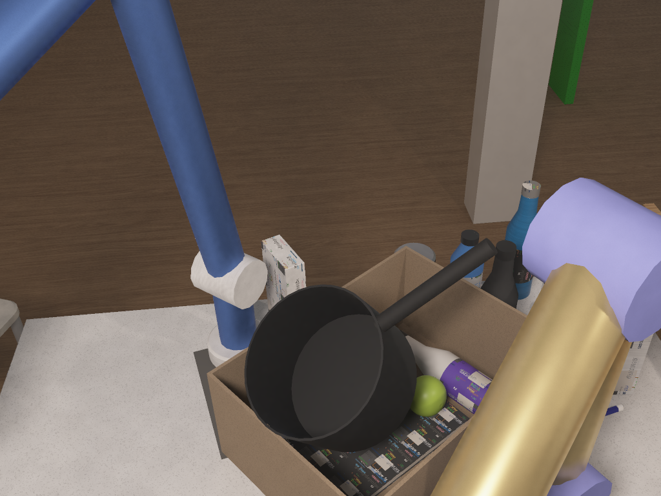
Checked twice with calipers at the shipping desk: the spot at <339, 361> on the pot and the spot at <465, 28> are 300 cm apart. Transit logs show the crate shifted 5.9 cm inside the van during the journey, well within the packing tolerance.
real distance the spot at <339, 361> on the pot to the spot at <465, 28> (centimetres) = 300
